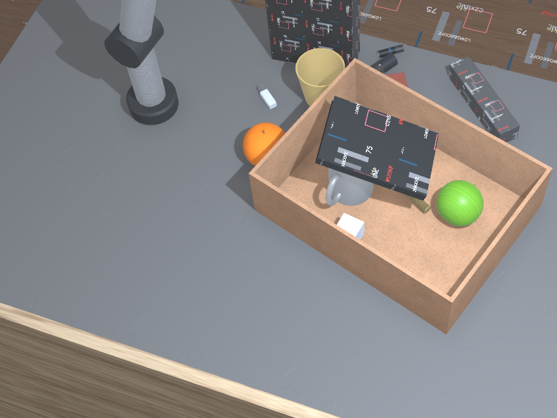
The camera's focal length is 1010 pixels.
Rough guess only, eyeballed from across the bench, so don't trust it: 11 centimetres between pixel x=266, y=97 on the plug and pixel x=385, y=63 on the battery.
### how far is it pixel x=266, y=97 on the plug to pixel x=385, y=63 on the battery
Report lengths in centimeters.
23

